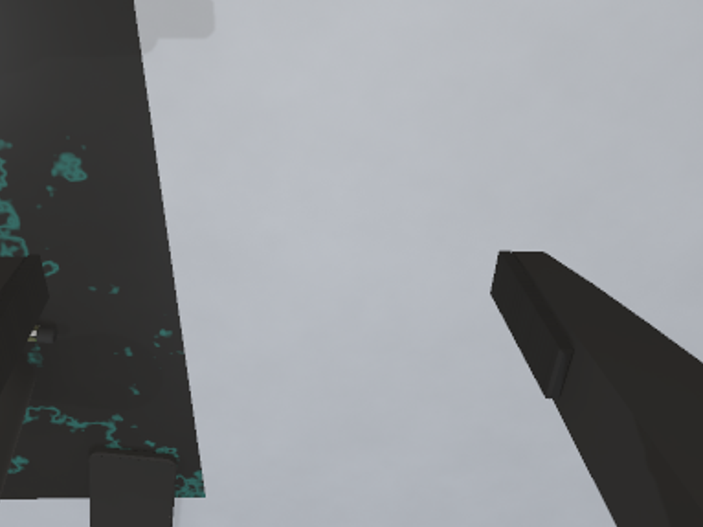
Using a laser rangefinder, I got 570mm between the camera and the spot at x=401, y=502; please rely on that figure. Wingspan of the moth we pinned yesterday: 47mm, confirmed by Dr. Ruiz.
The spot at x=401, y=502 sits 570mm from the camera.
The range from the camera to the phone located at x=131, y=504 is 531mm.
